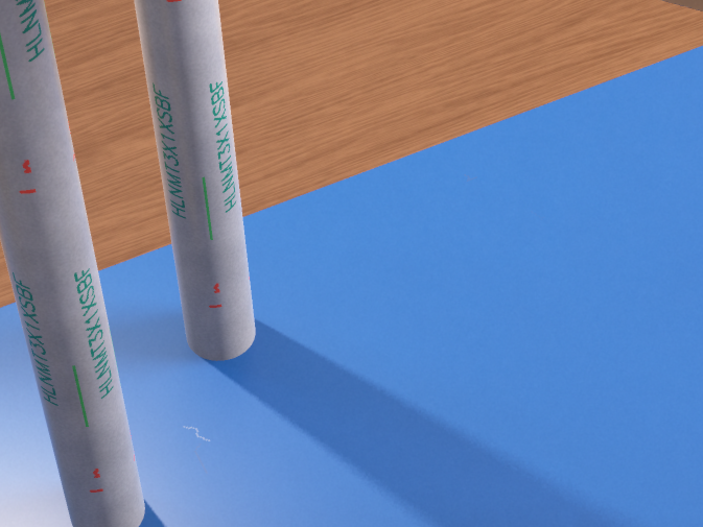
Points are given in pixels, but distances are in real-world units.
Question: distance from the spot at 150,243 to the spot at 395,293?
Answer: 119.7 cm

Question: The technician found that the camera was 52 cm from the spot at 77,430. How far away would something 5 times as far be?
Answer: 260 cm

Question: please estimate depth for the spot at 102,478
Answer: 53.7 cm

